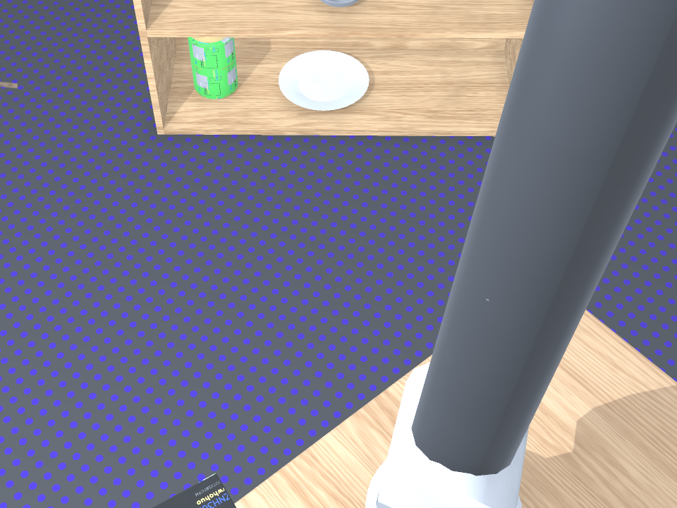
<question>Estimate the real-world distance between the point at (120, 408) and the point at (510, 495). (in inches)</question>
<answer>roughly 38.6 inches</answer>
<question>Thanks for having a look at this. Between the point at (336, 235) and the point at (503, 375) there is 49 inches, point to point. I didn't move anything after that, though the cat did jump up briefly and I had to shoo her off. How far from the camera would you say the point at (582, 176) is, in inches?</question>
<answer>roughly 15.3 inches</answer>
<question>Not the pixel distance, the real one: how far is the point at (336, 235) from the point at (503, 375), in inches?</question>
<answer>49 inches</answer>
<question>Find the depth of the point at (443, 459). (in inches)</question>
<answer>roughly 23.5 inches</answer>
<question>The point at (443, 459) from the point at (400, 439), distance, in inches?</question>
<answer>roughly 1.8 inches</answer>
